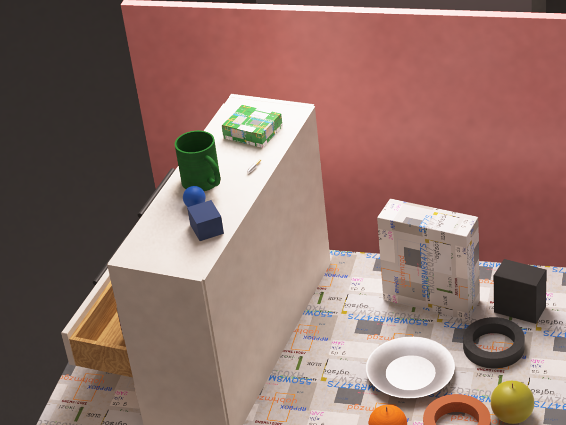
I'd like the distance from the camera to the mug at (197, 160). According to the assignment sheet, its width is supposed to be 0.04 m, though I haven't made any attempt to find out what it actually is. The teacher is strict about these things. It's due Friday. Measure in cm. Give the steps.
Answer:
True span ~ 6.6 cm
Opposite edges: (178, 164), (217, 157)
Span in pixels = sqrt((217 - 178)**2 + (164 - 157)**2) = 40 px
Focal length ~ 1410 px
Depth = focal length * true span / span in pixels = 1410 * 6.6 / 40 = 232.7 cm
